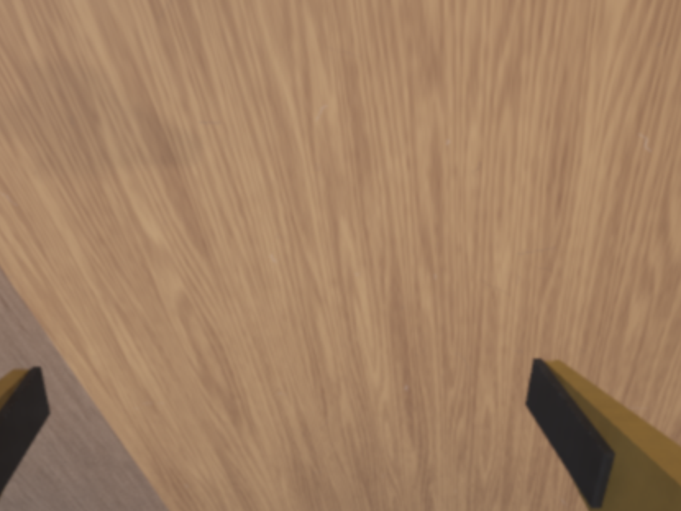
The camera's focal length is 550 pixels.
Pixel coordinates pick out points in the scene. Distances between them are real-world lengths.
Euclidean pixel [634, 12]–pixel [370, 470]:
31.6cm
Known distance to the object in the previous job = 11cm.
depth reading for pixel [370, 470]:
38.8cm
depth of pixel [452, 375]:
31.2cm
